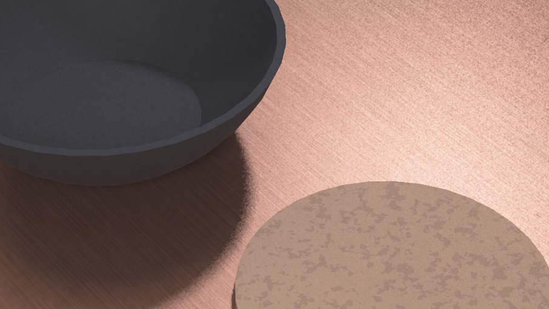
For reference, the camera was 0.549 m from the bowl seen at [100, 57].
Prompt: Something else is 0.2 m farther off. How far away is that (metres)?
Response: It works out to 0.749 m.

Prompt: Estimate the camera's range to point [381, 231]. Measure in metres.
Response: The depth is 0.482 m.

